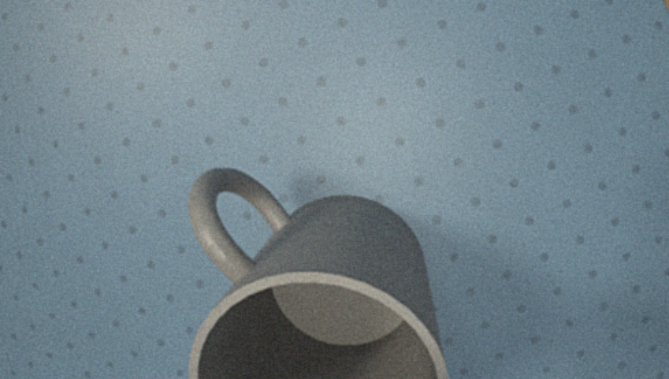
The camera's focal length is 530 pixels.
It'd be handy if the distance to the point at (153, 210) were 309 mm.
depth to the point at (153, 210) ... 269 mm
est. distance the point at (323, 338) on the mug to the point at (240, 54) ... 149 mm
